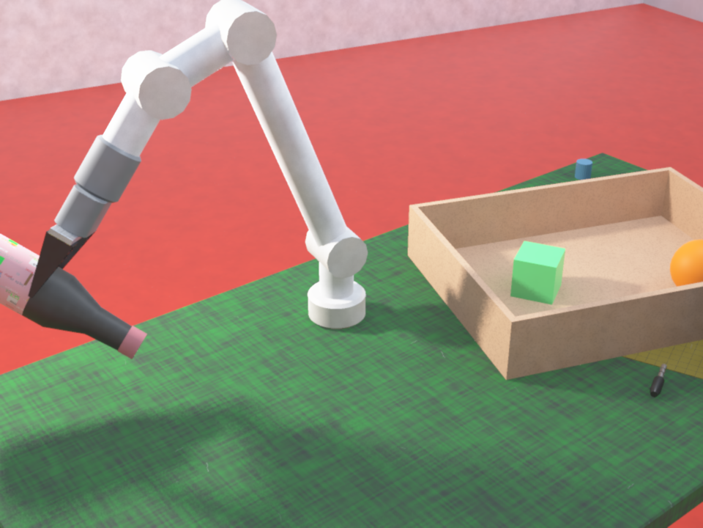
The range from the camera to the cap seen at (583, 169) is 151.3 cm.
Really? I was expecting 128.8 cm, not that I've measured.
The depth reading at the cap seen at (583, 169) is 151.3 cm.
